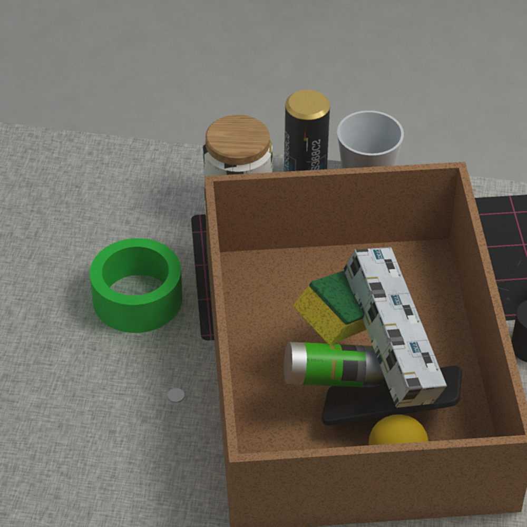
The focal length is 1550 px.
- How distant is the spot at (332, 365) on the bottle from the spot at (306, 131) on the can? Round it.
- 34 centimeters
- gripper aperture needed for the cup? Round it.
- 8 centimeters
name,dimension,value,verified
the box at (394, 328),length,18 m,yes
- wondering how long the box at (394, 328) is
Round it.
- That 18 m doesn't fit this picture. I'd estimate 18 centimeters.
